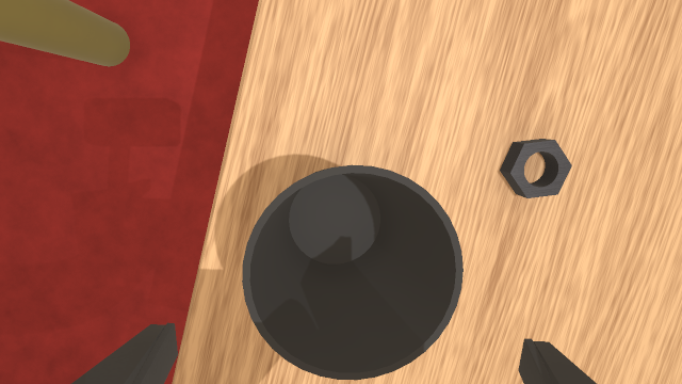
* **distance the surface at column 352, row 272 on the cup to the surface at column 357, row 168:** 11.7 centimeters
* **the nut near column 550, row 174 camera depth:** 31.5 centimeters
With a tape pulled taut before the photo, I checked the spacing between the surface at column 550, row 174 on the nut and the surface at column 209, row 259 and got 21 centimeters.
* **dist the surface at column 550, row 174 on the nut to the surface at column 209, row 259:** 21 centimeters
